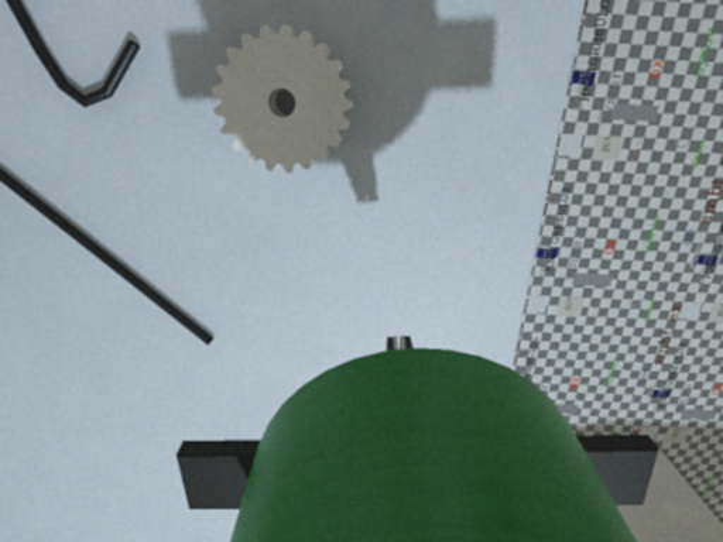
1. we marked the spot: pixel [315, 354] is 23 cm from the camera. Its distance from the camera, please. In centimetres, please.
23
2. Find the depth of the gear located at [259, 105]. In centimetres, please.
17.2
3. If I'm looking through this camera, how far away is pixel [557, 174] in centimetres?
92
